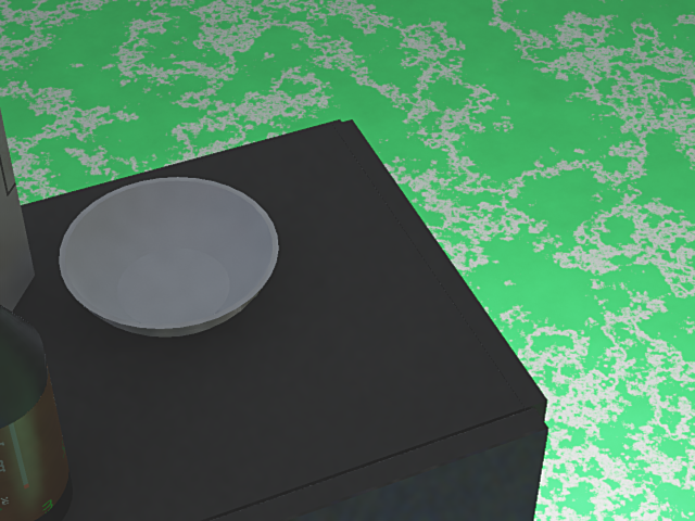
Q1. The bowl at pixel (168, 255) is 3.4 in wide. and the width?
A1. 3.4 in

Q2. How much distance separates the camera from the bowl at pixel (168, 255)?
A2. 23.9 in

